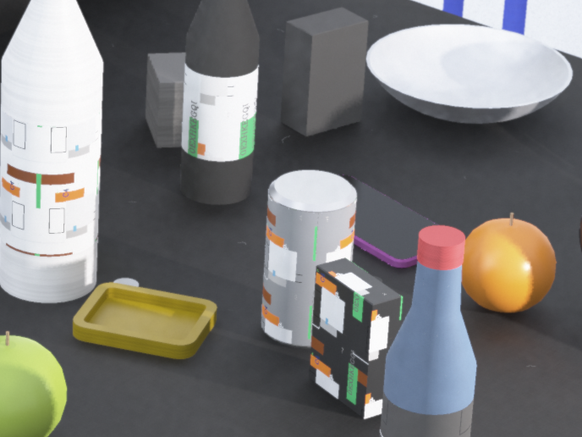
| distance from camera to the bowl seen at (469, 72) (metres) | 2.72 |
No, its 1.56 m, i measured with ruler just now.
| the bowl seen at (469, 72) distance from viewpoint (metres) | 1.56 |
